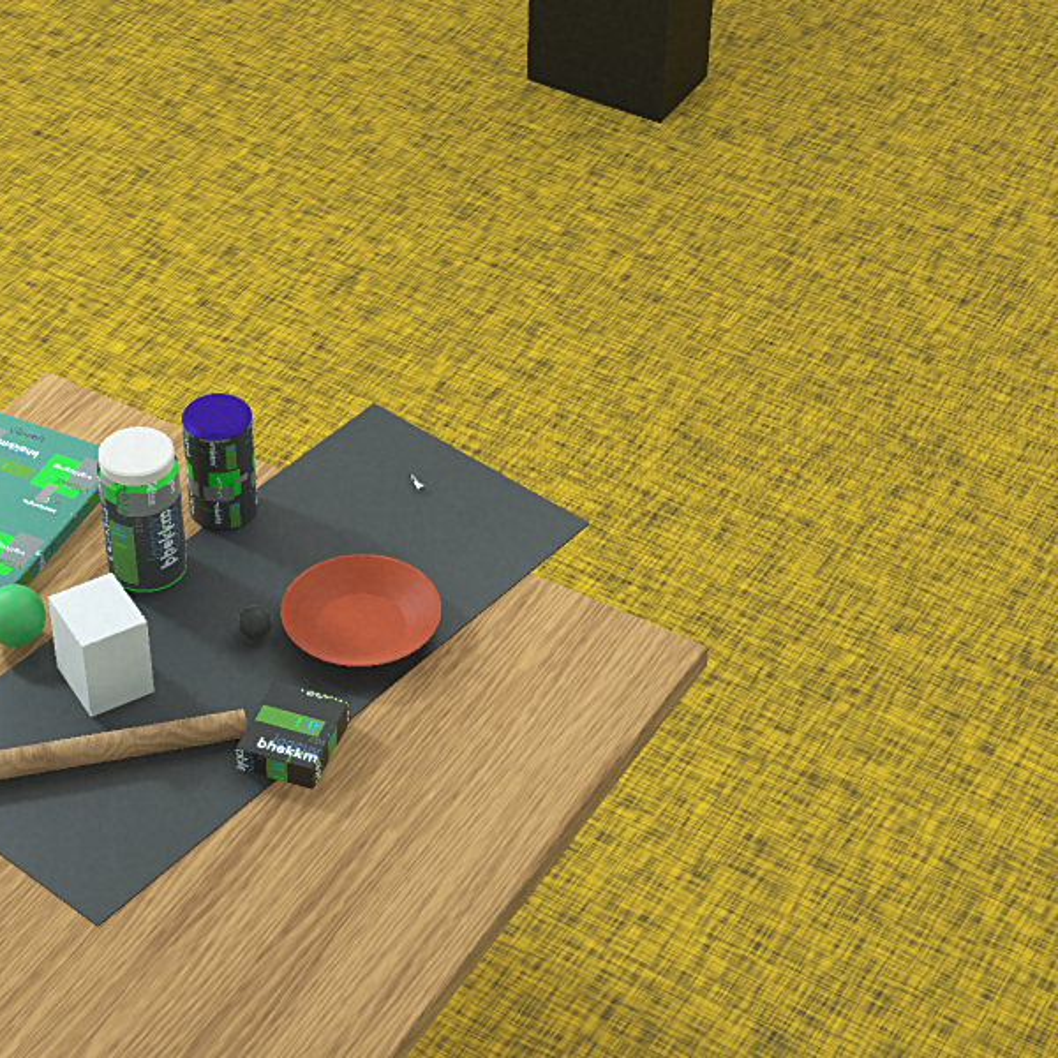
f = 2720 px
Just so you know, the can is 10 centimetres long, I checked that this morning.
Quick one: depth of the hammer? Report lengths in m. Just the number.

1.78

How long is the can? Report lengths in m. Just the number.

0.1

